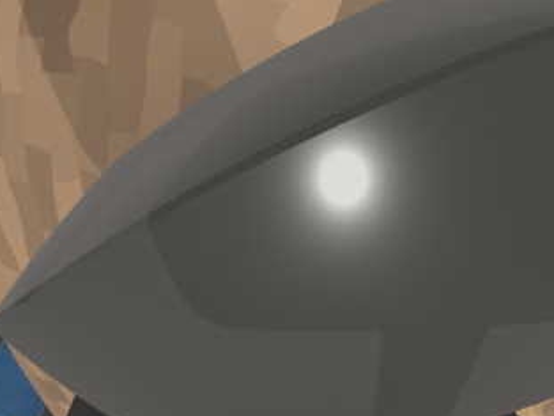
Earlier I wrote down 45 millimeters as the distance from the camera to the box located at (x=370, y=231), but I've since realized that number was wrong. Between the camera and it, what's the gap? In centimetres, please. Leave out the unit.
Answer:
3.6
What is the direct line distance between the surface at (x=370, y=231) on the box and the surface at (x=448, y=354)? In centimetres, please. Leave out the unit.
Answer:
2.5
